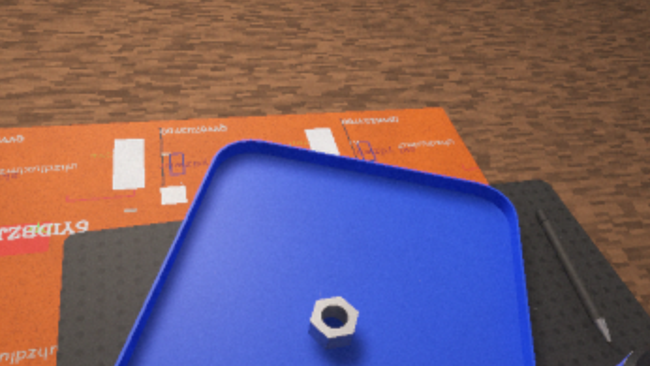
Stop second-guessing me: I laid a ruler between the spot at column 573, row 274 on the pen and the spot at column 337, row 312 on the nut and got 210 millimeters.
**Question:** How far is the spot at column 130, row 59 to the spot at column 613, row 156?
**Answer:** 1958 millimeters

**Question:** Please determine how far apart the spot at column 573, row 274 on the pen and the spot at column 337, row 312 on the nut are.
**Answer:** 210 millimeters

